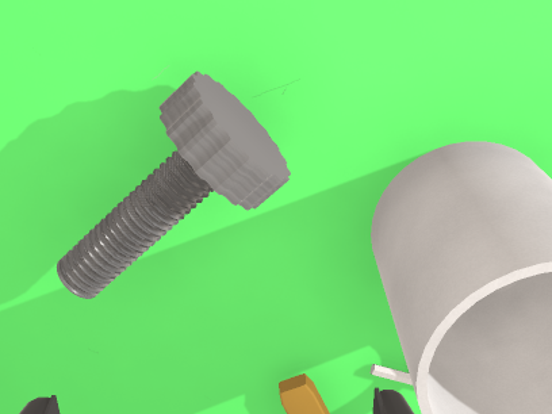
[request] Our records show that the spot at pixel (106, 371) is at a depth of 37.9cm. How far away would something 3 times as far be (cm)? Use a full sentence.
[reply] It works out to 113.7cm.
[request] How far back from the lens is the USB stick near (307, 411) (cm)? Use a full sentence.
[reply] The range from the camera to the USB stick near (307, 411) is 37.6cm.
